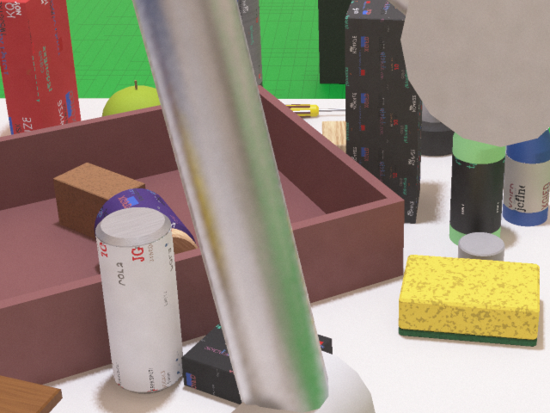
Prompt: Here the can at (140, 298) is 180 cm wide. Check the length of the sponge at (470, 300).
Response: About 11 cm

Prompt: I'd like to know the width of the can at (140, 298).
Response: That 180 cm doesn't fit this picture. I'd estimate 5.1 cm.

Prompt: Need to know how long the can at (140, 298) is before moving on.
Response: About 14 cm

